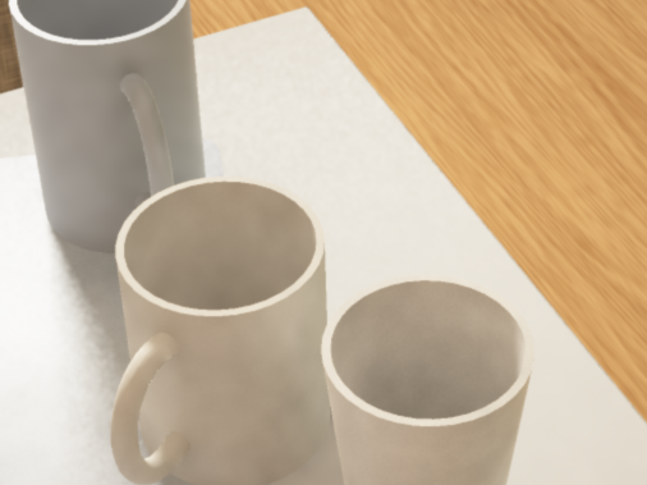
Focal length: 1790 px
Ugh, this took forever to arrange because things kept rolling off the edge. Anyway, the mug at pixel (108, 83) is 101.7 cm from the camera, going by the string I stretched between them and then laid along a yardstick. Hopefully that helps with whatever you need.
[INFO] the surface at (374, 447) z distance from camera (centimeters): 81.1
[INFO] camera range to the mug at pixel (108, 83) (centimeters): 101.7
